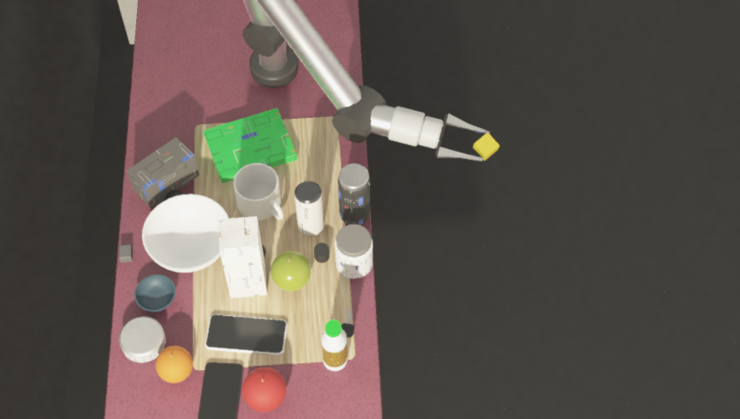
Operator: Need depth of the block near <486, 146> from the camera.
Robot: 2.26 meters.
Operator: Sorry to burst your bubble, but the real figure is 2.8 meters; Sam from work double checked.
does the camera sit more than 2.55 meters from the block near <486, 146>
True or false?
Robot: True.
